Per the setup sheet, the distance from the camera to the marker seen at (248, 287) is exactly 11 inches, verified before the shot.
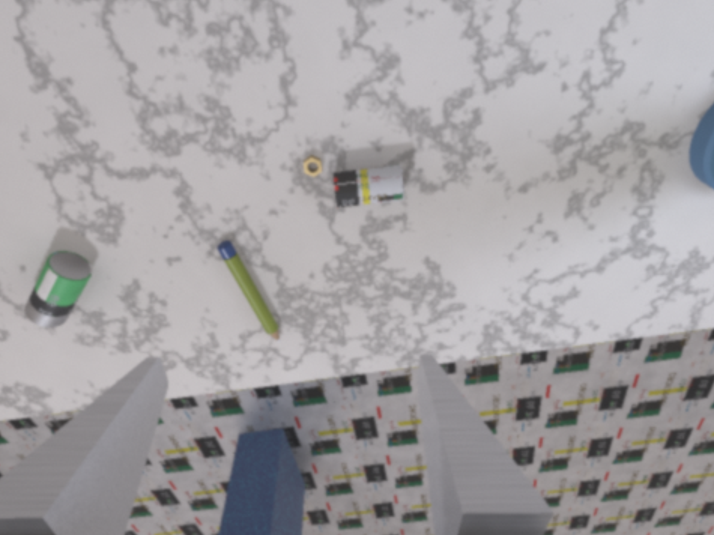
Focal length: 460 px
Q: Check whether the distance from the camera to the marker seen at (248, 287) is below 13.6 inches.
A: yes
